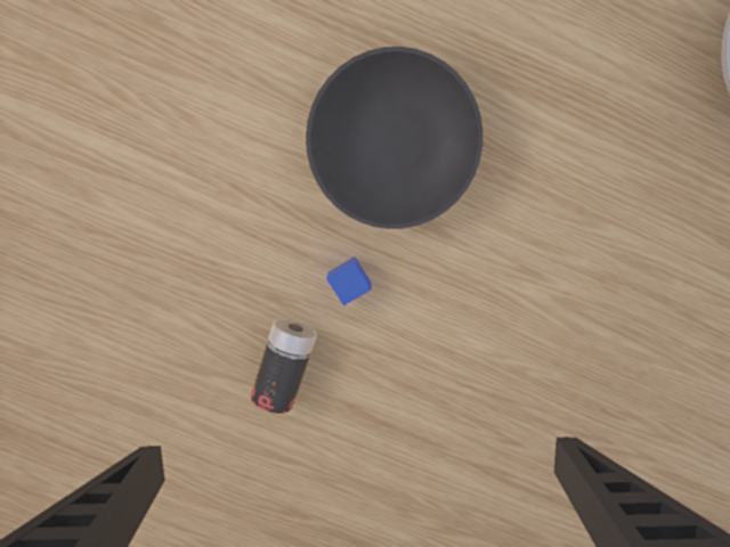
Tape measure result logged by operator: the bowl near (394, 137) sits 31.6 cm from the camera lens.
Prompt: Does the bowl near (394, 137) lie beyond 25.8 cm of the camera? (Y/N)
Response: Y

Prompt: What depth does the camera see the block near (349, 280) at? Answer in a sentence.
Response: Along the camera's viewing axis, the block near (349, 280) is 31.8 cm out.

